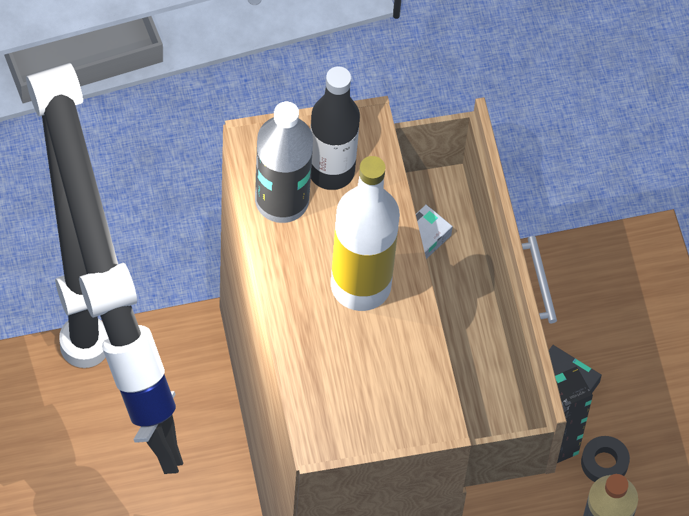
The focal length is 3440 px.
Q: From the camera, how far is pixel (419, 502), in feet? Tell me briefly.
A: 14.2 feet or so.
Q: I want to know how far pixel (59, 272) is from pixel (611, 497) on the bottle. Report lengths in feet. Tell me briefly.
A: 4.7 feet or so.
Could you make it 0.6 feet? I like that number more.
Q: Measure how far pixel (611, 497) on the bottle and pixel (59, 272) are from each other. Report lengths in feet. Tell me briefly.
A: 4.7 feet or so.
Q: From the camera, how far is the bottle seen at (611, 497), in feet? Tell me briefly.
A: The depth is 15.1 feet.
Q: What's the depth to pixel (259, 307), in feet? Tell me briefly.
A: About 14.1 feet.
